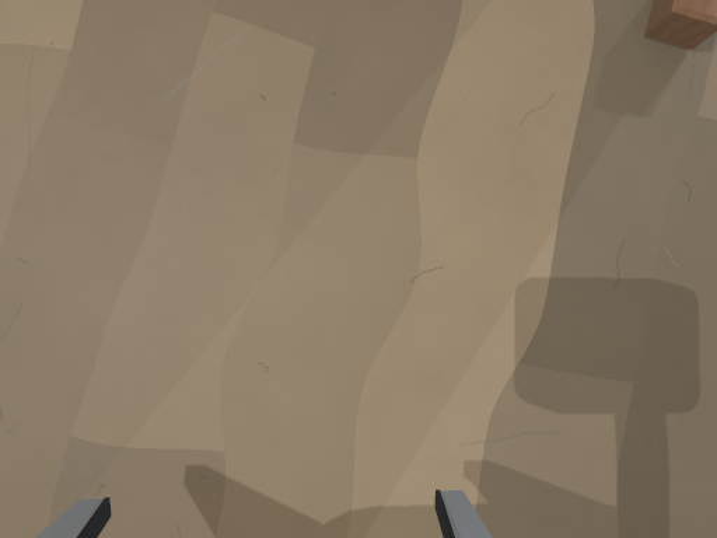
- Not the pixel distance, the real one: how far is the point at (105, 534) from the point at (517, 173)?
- 0.188 m.
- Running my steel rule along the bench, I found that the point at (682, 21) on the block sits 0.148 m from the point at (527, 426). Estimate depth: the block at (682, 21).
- 0.174 m.
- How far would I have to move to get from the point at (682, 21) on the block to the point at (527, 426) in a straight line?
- 0.148 m.
